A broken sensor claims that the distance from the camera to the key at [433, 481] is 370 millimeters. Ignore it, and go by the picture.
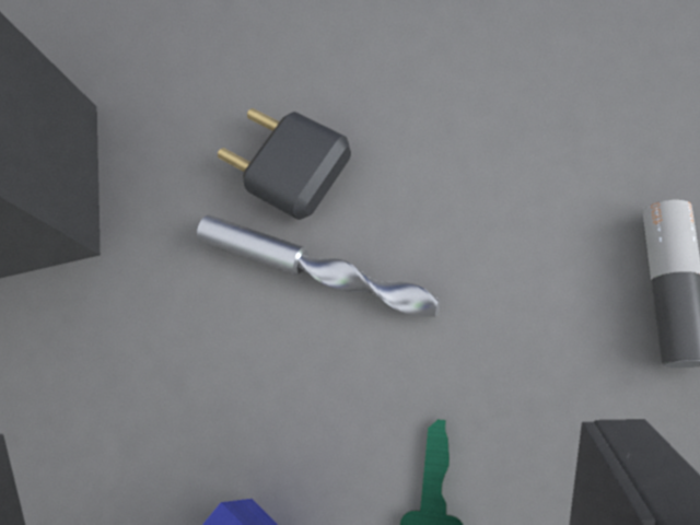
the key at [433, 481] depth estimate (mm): 180
